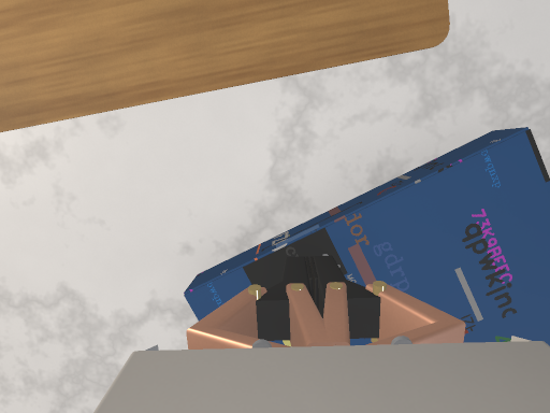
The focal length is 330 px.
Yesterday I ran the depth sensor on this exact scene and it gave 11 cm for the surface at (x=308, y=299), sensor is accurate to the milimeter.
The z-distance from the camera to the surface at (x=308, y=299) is 11 cm.
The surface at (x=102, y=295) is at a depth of 20.2 cm.
